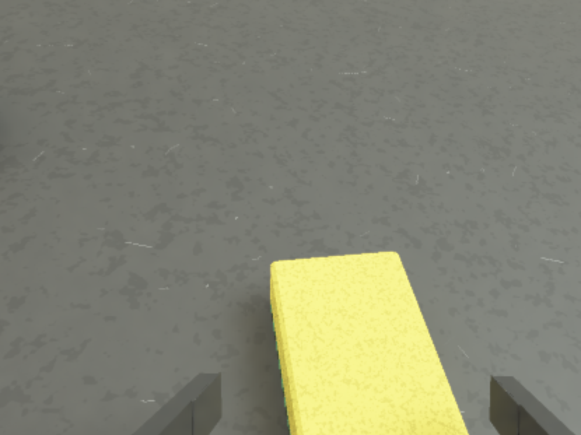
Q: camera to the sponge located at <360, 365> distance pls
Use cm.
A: About 18.7cm
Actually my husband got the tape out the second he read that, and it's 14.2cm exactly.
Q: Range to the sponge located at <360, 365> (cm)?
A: 14.2cm
